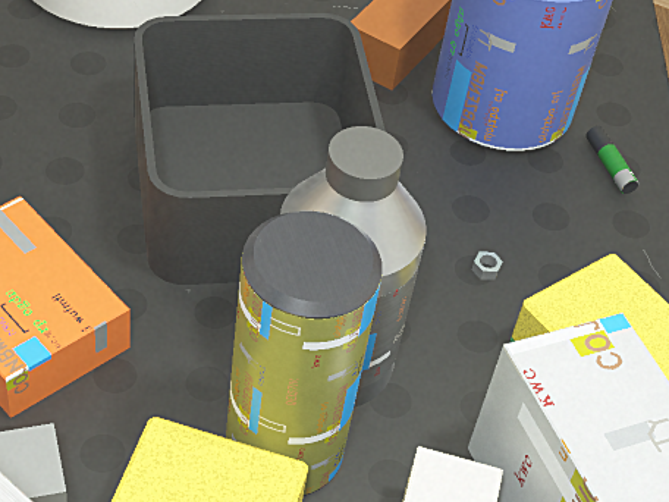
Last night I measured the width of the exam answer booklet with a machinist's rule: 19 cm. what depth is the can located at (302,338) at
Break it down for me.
Actual size ≈ 5.0 cm
Edges: (235, 337), (361, 364)
Apparent size = √((361 - 235)² + (364 - 337)²) = 129 px
Focal length ≈ 1330 px
Depth = focal length · actual size / apparent size = 1330 · 5.0 / 129 = 51.6 cm
